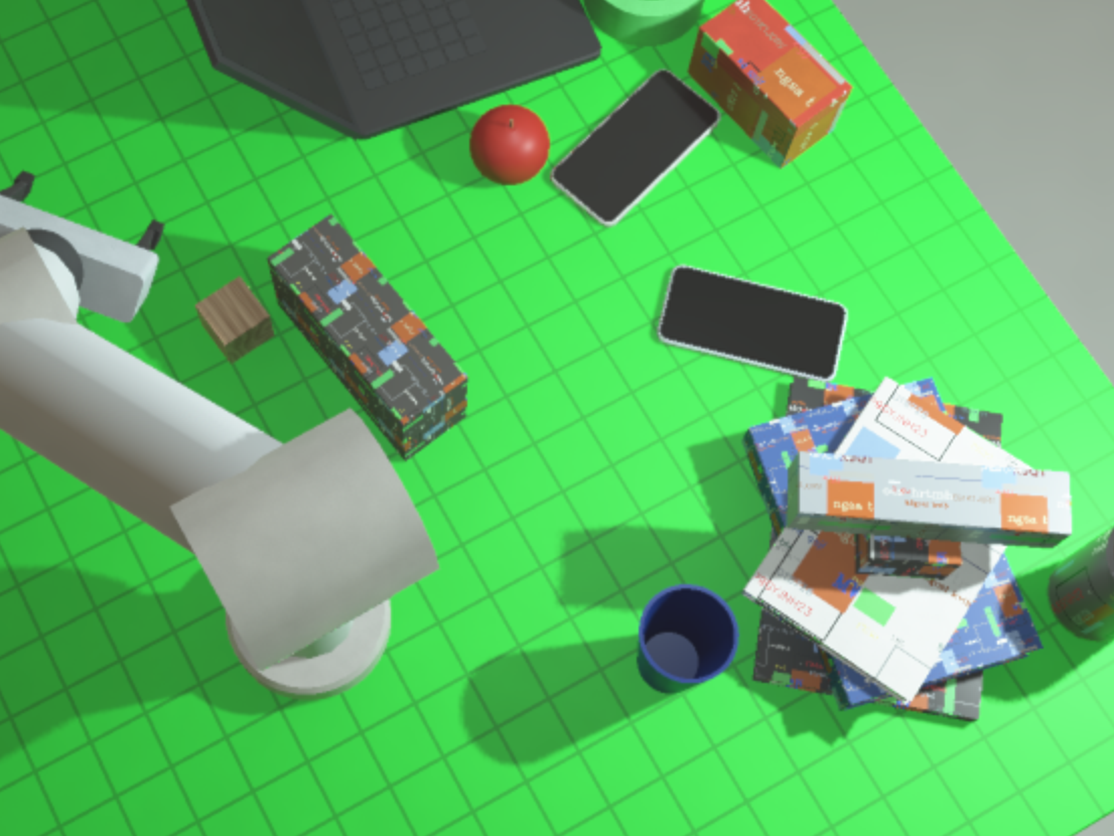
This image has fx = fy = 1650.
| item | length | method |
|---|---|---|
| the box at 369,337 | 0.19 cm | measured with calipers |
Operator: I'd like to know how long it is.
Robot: Roughly 0.19 m. The 0.19 cm figure must have the wrong number or unit.
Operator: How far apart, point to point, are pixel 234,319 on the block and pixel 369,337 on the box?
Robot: 0.13 m
